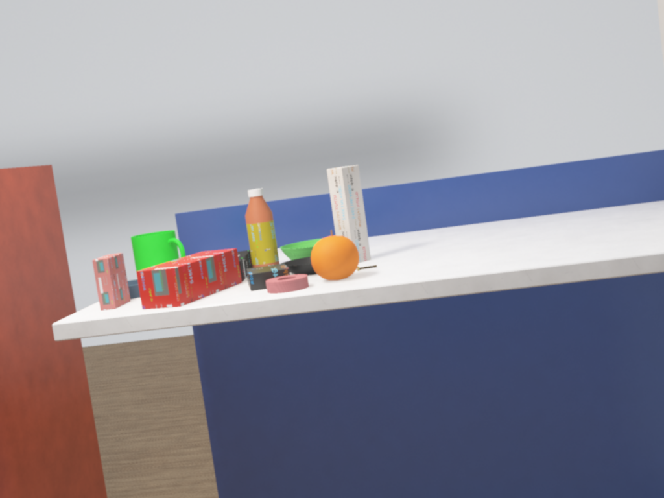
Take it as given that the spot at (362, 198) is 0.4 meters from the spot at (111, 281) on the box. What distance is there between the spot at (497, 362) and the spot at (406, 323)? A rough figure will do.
approx. 0.2 meters
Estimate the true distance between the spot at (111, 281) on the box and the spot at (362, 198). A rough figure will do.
0.4 meters
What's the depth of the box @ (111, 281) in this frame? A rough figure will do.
approx. 1.3 meters
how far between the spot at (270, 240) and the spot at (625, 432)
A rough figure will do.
approx. 0.8 meters
